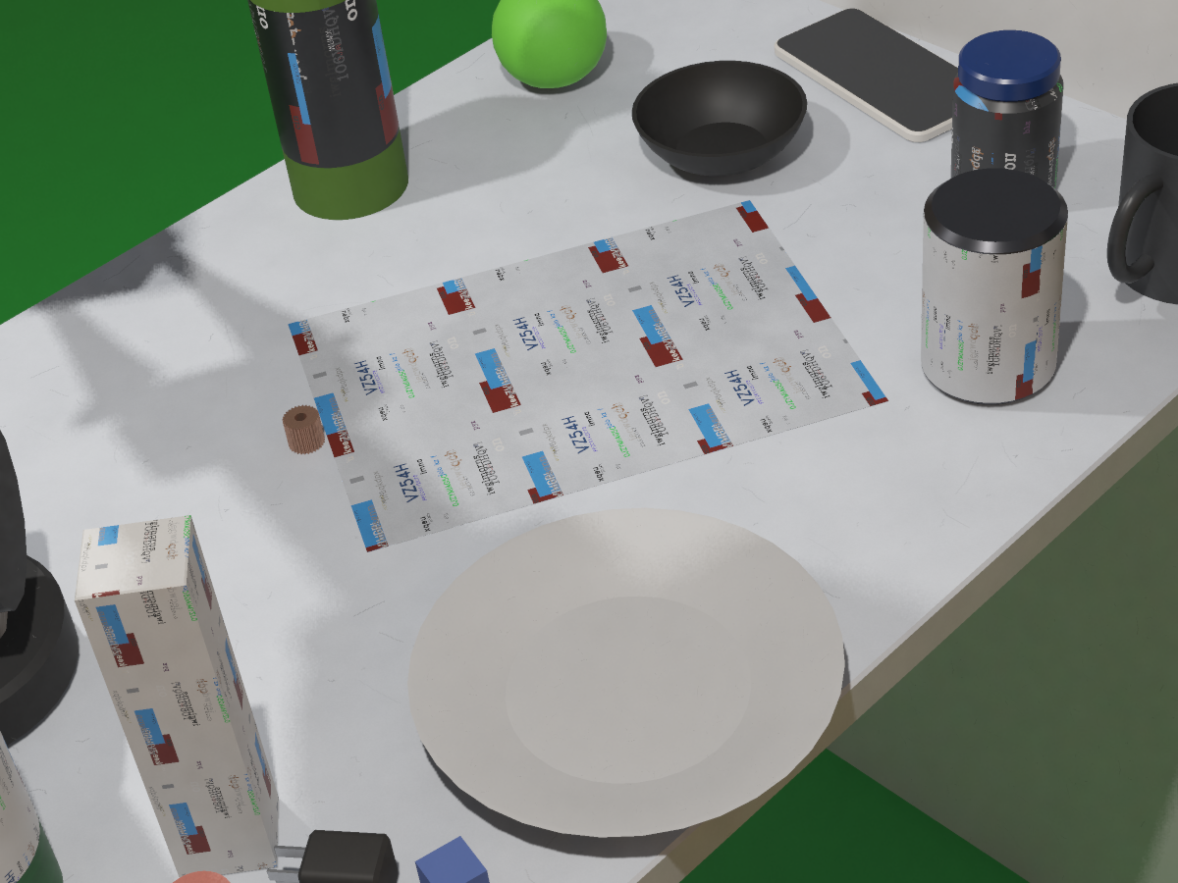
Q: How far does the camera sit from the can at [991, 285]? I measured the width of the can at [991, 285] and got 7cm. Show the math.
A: True size = 7.0 cm (given)
Edge pixels: (922, 282), (1061, 290)
Apparent size = √((1061 − 922)² + (290 − 282)²) = 139 px
Focal length ≈ 2030 px
Depth = focal length × true size ÷ apparent size = 2030 × 7.0 ÷ 139 = 102.2 cm
